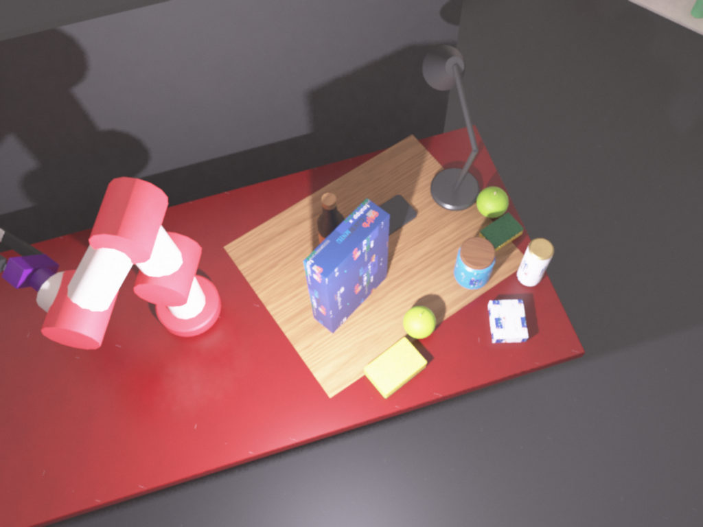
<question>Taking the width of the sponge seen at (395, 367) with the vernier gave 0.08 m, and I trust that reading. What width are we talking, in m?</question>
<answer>0.08 m.</answer>
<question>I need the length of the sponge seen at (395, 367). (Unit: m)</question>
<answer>0.12 m.</answer>
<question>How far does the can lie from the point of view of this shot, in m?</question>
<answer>1.55 m.</answer>
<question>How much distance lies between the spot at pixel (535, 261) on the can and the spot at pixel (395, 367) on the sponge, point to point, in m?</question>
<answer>0.38 m.</answer>
